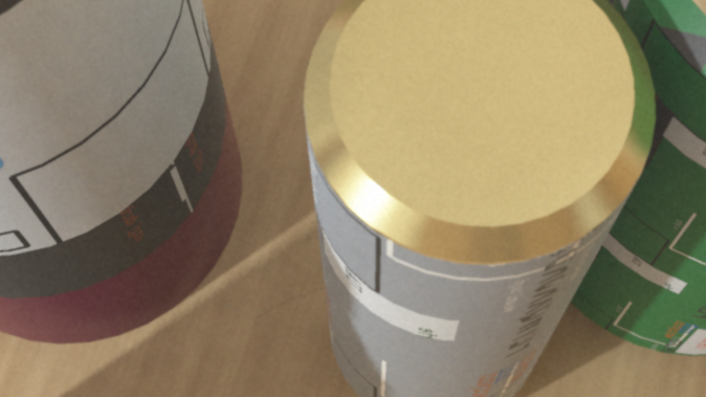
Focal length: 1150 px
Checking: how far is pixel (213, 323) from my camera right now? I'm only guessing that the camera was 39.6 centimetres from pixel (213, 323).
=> 29.6 centimetres.
